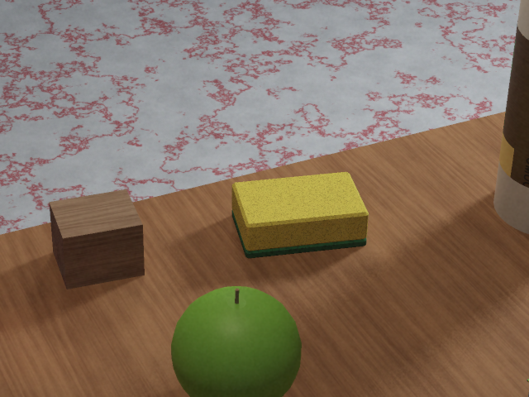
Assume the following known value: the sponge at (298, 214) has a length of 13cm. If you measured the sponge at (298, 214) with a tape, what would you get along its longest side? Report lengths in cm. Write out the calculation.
Real size = 13.0 cm (from the question)
There's nothing to calculate: the length is 13.0 cm.
